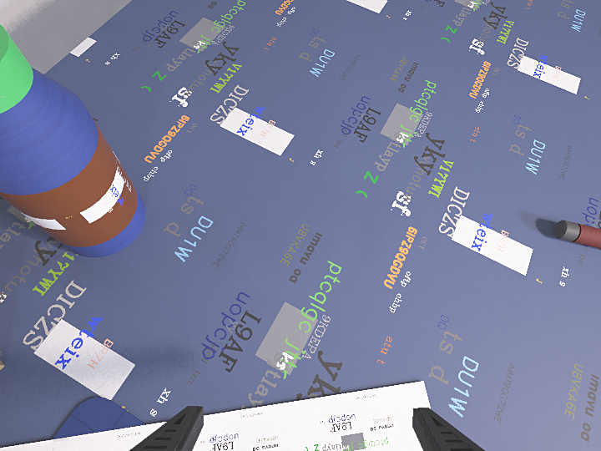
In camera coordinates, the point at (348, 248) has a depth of 21.4cm.
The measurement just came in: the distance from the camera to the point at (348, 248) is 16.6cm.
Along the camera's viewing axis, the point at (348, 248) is 16.6cm out.
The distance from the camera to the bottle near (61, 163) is 10.7cm.
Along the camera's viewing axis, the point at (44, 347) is 14.1cm out.
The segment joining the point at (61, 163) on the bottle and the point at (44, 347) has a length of 7.5cm.
